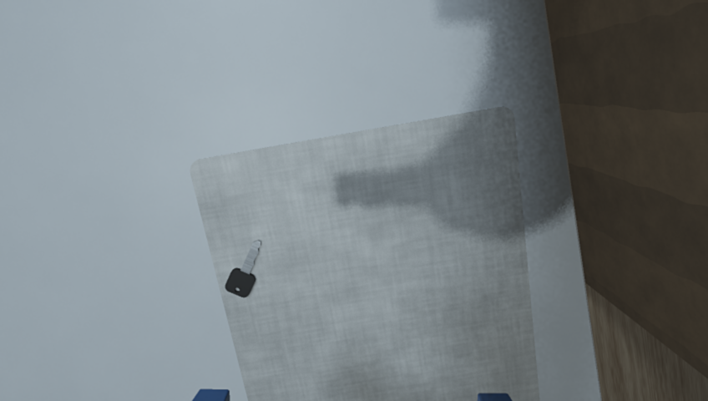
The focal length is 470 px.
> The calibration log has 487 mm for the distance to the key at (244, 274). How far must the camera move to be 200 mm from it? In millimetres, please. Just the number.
287
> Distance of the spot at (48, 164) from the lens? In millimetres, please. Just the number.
461
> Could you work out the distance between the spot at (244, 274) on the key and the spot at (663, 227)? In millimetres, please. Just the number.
1024
